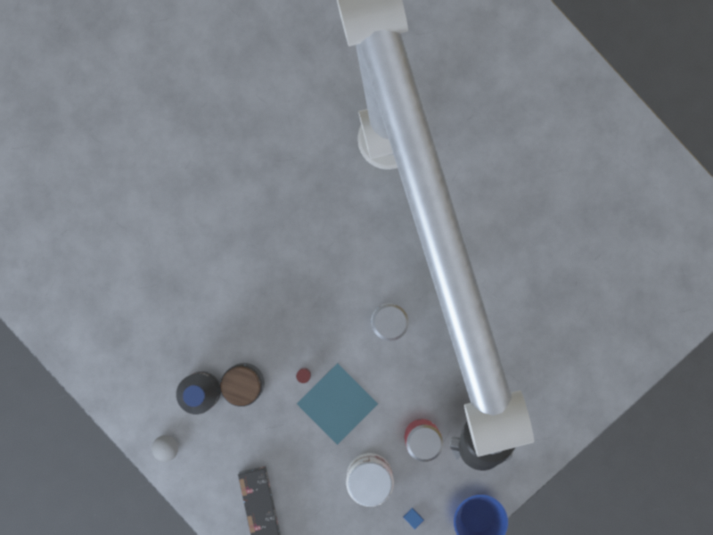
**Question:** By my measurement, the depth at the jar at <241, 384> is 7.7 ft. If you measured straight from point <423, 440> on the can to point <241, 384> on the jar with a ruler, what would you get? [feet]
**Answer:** 0.8 ft.

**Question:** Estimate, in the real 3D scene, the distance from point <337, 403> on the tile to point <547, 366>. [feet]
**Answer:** 0.9 ft.

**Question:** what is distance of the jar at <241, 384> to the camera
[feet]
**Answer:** 7.7 ft.

